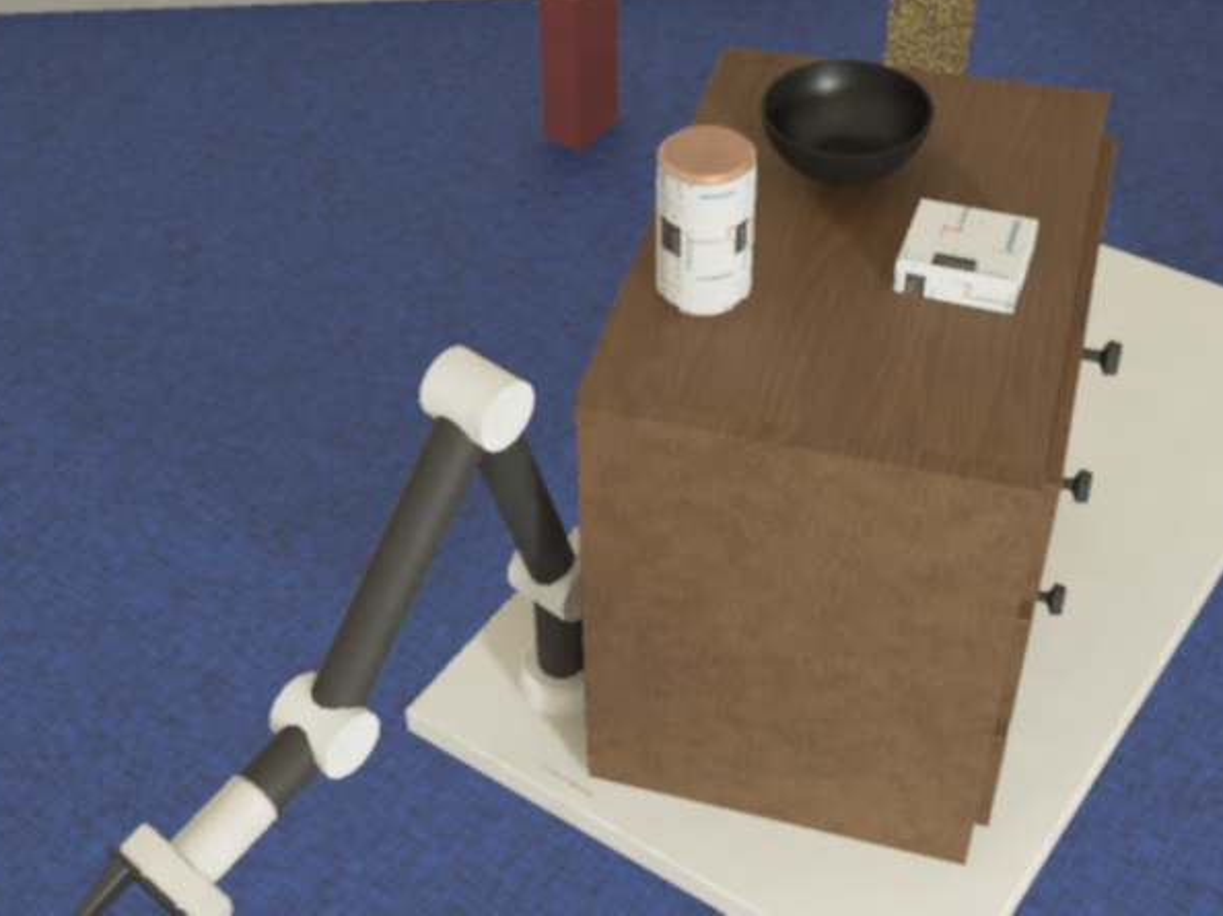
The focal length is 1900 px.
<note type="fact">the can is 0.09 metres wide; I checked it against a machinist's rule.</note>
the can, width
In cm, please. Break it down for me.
True span ≈ 9.0 cm (as stated)
There's nothing to calculate: the width is 9.0 cm.
